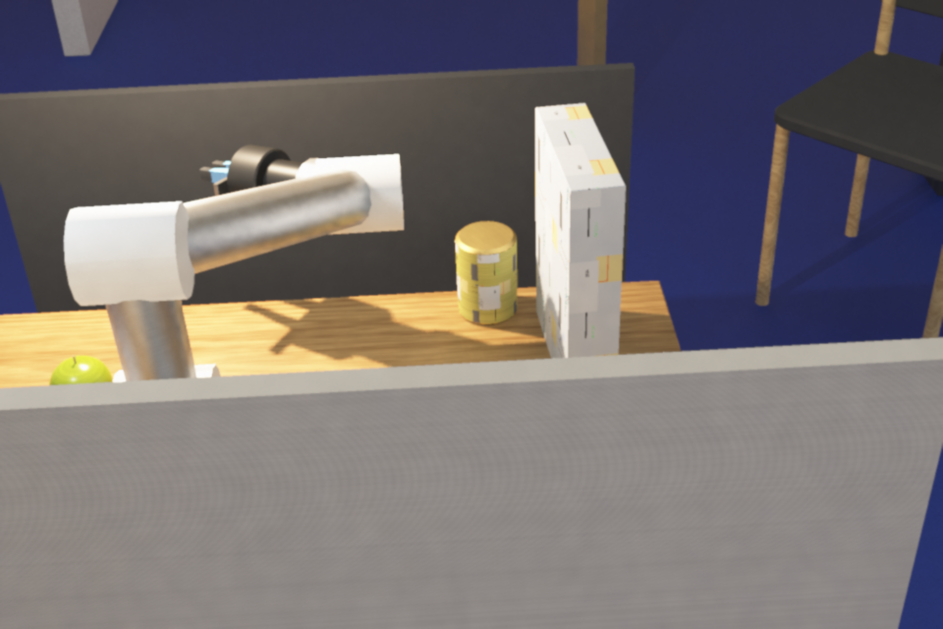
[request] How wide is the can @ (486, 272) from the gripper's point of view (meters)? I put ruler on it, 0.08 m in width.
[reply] 0.08 m.
